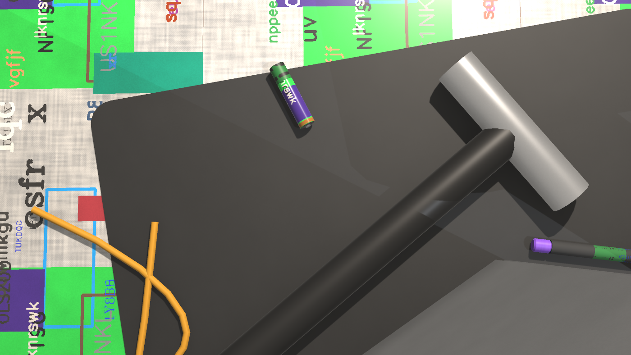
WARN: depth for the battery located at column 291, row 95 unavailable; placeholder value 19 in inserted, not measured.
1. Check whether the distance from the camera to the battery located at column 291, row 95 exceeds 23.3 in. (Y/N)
N
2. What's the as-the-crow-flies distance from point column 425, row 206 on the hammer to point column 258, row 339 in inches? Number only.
5
